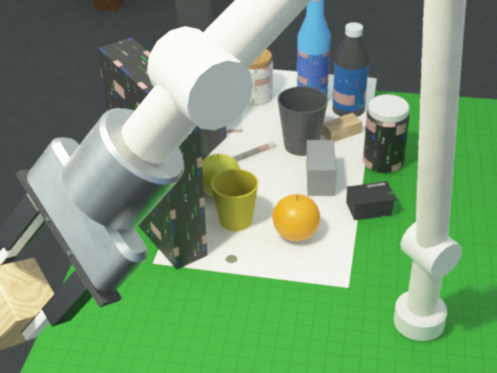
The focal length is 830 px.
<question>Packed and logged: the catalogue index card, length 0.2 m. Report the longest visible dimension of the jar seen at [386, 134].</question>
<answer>About 0.13 m</answer>
